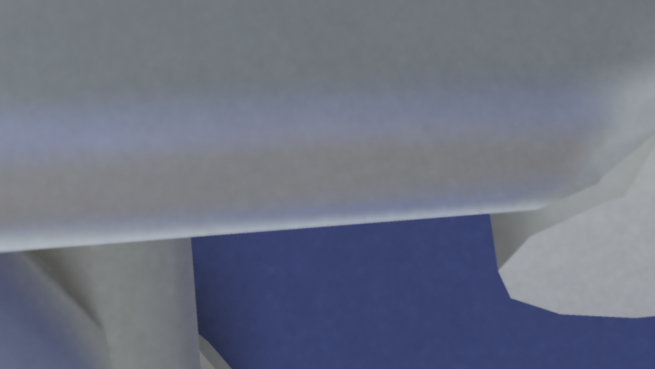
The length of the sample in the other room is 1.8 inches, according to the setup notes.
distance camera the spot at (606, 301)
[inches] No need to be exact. 15 inches
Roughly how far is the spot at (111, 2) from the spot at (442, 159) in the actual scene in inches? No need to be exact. 3 inches
